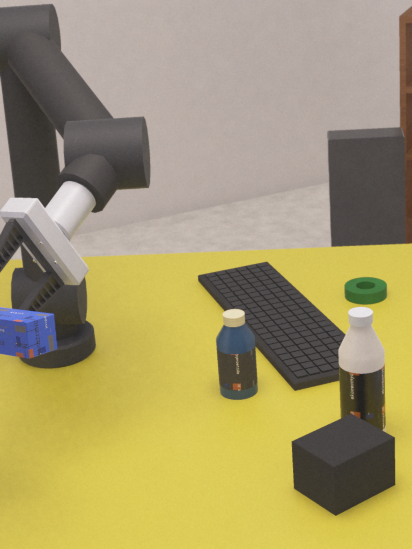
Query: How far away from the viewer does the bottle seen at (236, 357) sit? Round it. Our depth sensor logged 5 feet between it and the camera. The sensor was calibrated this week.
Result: 5 feet
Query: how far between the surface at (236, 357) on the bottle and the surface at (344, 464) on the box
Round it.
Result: roughly 1 foot
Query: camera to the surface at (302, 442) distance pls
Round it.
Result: roughly 4 feet
